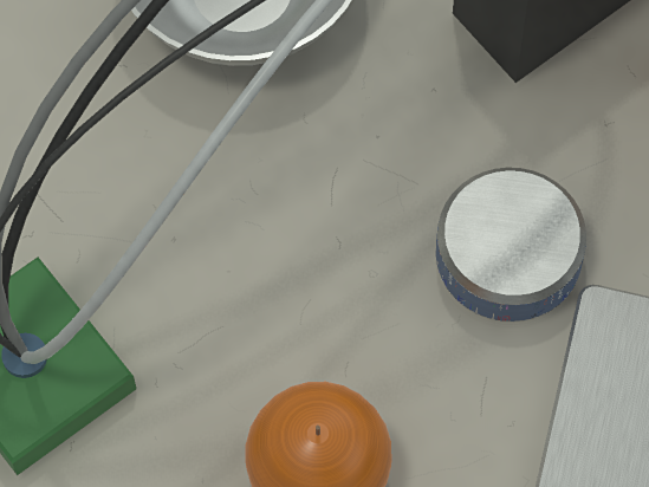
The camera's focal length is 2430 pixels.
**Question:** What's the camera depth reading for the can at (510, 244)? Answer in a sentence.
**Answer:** Measured from the camera, the can at (510, 244) is 1.38 m away.

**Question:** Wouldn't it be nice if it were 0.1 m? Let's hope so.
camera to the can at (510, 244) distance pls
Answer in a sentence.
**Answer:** Measured from the camera, the can at (510, 244) is 1.38 m away.

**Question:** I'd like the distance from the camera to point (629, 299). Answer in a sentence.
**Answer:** Along the camera's viewing axis, point (629, 299) is 1.39 m out.

